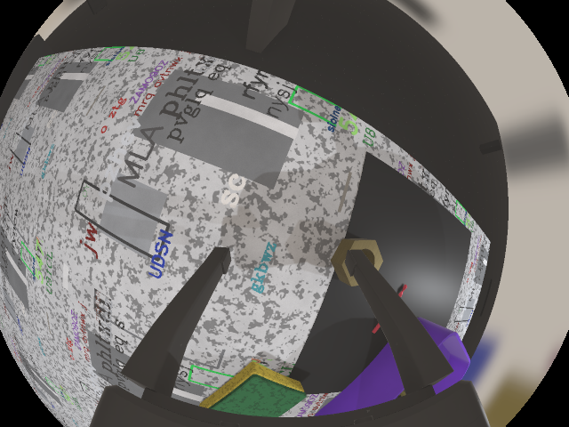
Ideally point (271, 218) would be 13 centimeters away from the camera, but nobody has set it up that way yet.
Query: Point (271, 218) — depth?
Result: About 15.2 centimeters.
